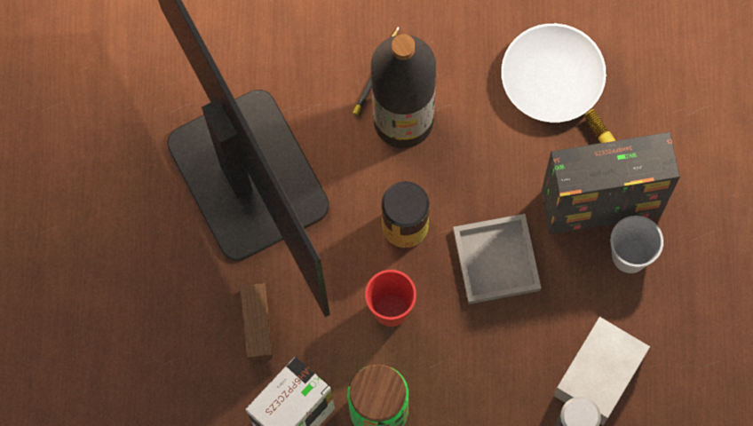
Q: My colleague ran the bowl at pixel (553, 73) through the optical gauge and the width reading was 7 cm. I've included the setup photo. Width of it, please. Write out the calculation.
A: True size: about 7.0 cm (given)
There's nothing to calculate: the width is 7.0 cm.
